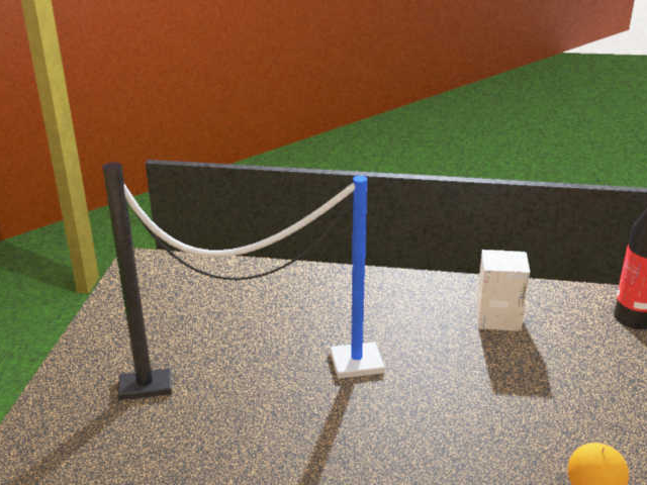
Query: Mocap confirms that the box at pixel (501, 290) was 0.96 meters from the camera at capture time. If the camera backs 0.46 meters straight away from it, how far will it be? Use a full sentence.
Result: Going by the figure you gave, it's 1.42 meters.
